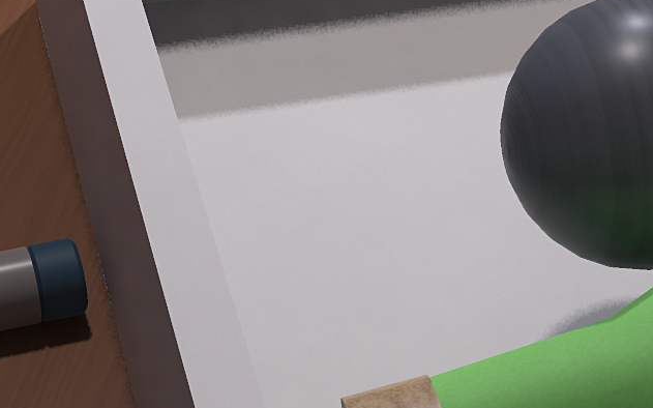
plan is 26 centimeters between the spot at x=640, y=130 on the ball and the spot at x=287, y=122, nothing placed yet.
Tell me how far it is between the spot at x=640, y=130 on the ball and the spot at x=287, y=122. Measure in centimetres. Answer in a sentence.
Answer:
They're about 14.1 centimeters apart.
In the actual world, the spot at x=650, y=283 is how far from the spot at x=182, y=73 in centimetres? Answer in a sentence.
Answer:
It's about 13.3 centimeters.
